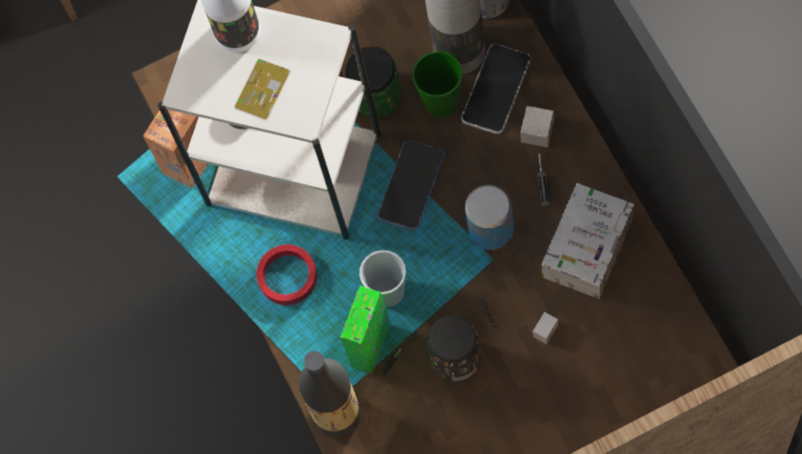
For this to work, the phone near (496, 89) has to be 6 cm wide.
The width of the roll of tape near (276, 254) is 10 cm.
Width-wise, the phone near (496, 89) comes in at 7 cm.
